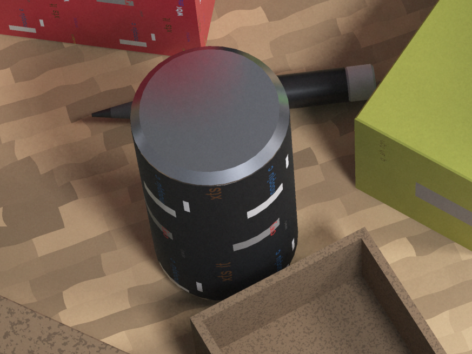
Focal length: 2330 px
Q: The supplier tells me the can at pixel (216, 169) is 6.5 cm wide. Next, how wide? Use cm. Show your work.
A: True size = 6.5 cm (as stated)
Answer: 6.5 cm
